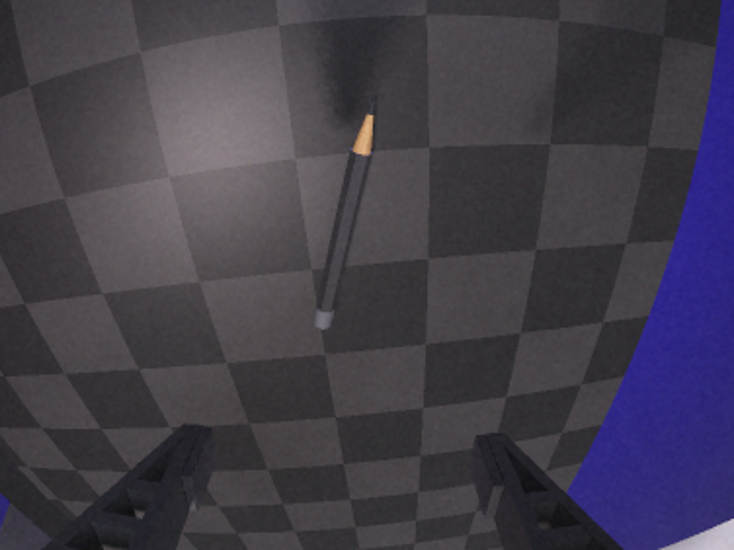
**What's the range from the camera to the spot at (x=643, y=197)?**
I'd say 0.22 meters.

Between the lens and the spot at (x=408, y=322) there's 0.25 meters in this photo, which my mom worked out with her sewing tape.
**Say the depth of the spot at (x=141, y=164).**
It's 0.19 meters away.

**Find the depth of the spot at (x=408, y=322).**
The answer is 0.25 meters.

